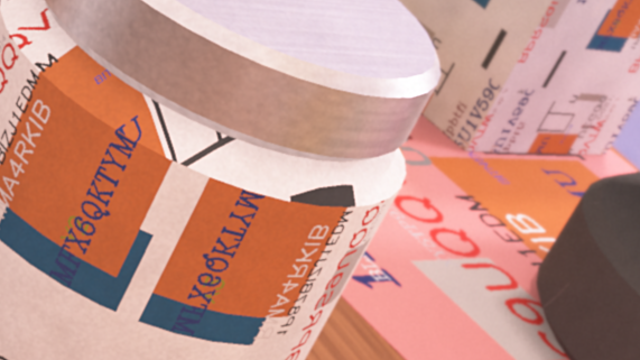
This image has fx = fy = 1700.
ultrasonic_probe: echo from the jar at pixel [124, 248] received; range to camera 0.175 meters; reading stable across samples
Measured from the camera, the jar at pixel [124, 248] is 0.175 meters away.
